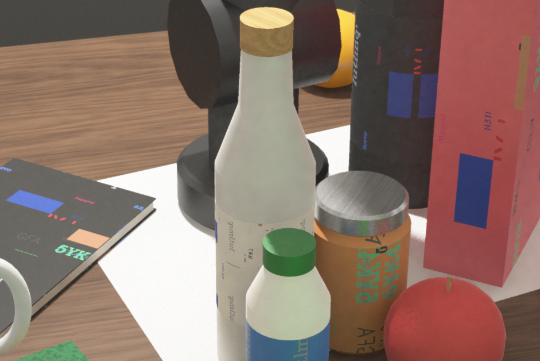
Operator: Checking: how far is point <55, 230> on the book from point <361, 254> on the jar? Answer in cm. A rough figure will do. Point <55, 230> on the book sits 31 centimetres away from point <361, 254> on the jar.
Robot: 31 centimetres
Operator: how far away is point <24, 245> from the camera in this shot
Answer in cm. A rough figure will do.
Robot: 114 centimetres
